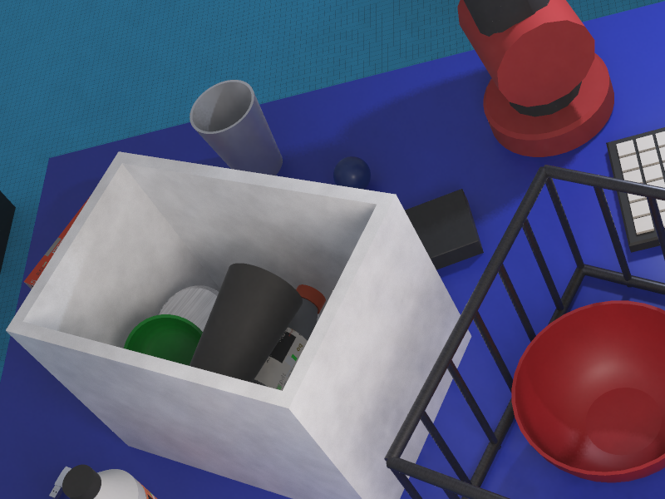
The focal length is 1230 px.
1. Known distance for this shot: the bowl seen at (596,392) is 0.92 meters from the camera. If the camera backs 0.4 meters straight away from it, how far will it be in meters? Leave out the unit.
1.32
